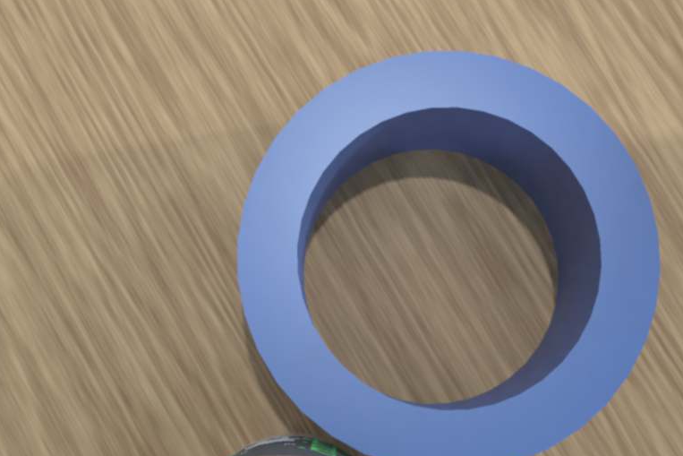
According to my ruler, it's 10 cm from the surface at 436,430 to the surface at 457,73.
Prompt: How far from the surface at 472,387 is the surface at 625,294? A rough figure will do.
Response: I get 7 cm.

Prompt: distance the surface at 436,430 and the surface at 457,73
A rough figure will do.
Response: According to the information above, 10 cm.

